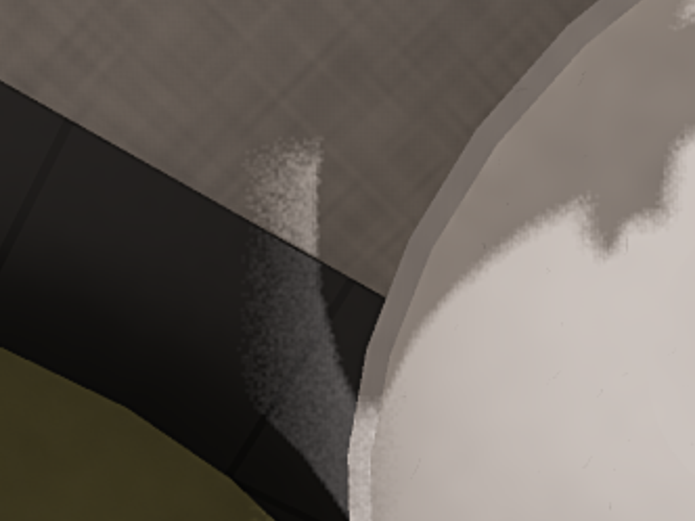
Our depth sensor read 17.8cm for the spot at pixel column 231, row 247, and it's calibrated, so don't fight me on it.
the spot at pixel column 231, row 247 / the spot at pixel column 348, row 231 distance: 2.1cm
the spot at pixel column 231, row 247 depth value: 17.8cm
